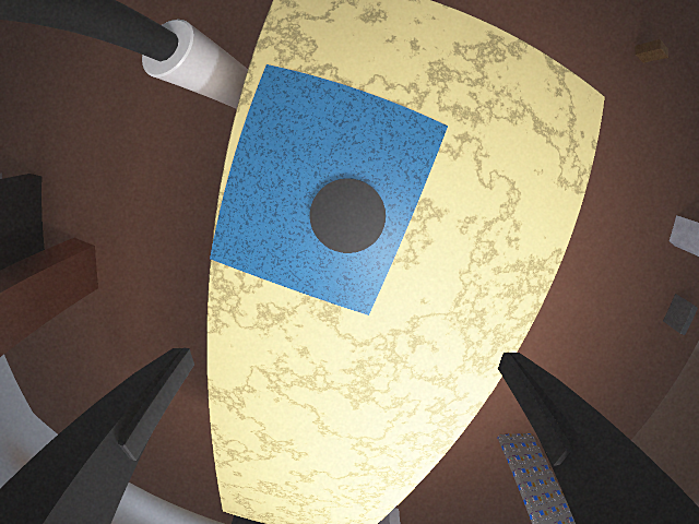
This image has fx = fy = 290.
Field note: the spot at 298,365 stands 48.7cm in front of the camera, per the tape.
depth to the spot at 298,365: 48.7cm
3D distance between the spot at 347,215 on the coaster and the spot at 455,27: 32.9cm
